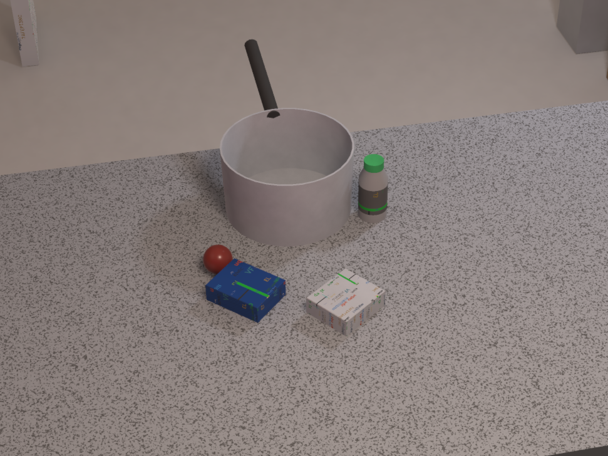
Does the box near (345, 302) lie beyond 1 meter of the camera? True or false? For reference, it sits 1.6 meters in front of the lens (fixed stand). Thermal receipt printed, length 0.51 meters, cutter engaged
True
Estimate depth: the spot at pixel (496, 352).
About 1.56 meters
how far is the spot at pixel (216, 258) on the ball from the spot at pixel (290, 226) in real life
About 0.12 meters
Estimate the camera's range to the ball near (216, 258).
About 1.66 meters
